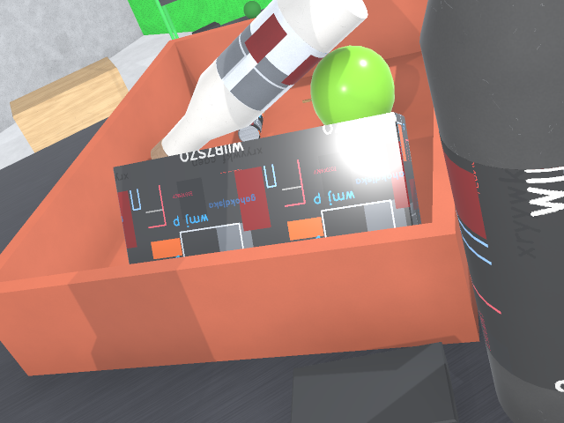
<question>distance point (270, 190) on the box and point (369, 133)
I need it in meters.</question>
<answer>approximately 0.069m</answer>
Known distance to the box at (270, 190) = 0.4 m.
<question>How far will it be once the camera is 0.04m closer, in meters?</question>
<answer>0.36m</answer>
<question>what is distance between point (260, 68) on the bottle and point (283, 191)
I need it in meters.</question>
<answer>approximately 0.166m</answer>
